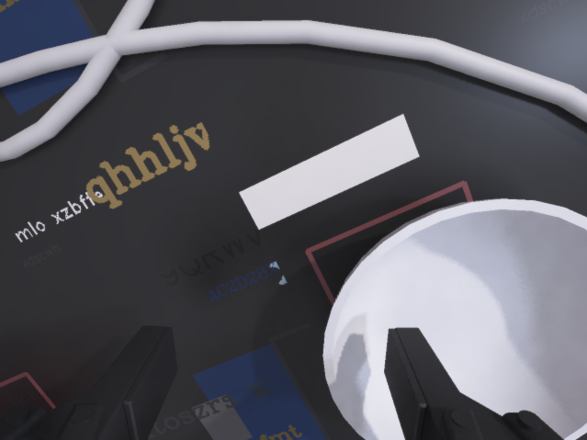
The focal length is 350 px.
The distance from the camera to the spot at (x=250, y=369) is 15 cm.
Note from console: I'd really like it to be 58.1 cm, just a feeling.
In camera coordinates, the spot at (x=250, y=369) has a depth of 15 cm.
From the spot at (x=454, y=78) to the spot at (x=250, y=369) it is 13.6 cm.
